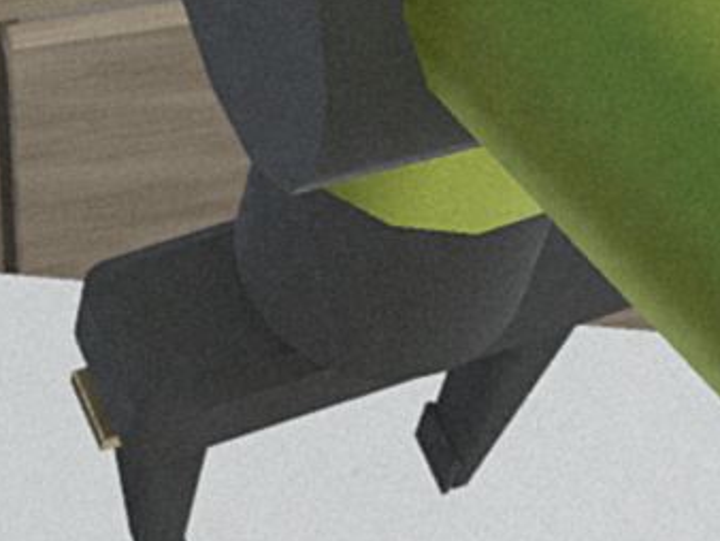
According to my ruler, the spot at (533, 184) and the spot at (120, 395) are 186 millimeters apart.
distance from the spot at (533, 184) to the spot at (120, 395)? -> 186 millimeters
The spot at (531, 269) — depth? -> 816 millimeters
